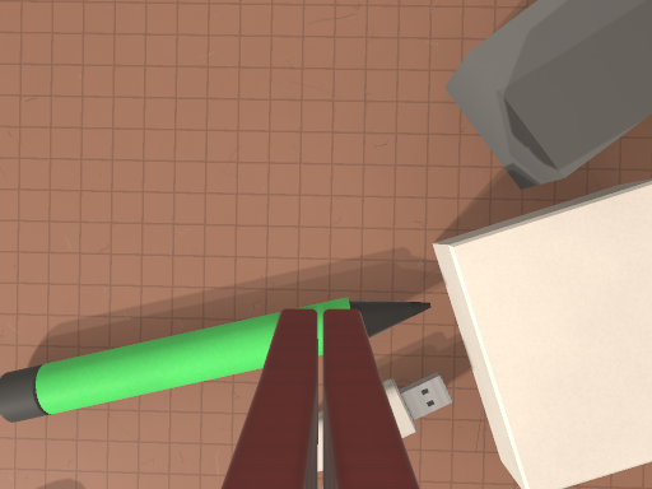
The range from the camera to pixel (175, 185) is 16.9 centimetres.
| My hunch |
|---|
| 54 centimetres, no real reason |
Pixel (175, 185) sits 16.9 centimetres from the camera.
